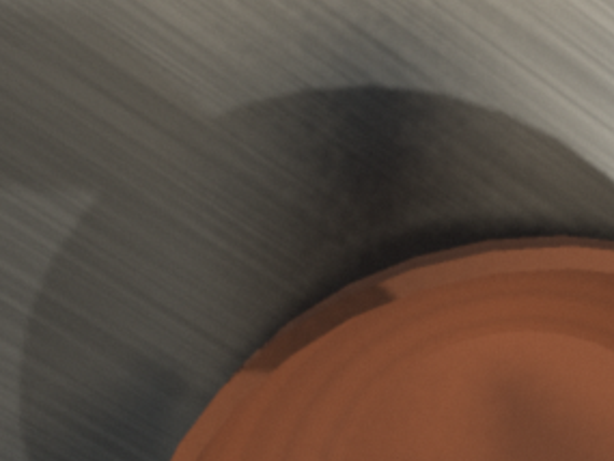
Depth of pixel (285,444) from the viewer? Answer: 0.166m.
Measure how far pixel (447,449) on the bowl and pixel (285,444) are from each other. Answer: 0.028m.
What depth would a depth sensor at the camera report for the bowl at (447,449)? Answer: 0.172m.
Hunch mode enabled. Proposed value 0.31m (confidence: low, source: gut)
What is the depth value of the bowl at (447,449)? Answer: 0.172m.
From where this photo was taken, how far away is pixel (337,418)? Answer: 0.169m.
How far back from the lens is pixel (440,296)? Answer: 0.153m.
